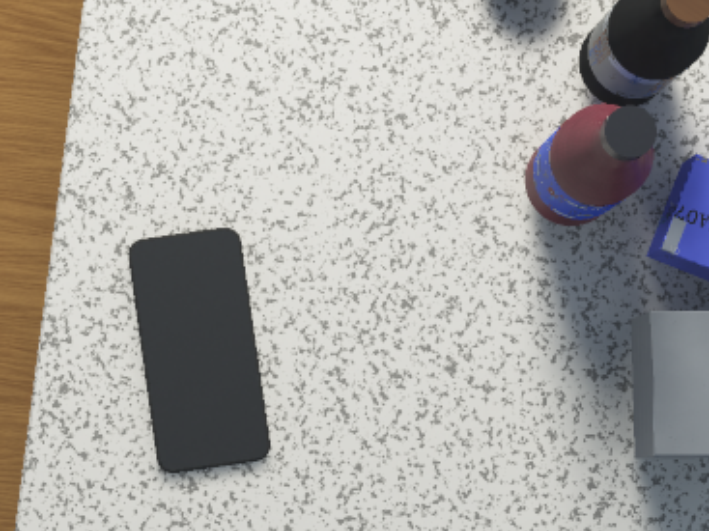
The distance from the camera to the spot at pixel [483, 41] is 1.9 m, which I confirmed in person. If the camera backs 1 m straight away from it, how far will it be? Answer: It works out to 2.9 m.
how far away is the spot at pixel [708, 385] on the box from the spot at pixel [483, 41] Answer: It comes to 0.28 m.
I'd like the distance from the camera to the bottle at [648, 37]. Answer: 1.73 m.
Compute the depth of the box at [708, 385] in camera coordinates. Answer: 1.81 m from the camera.
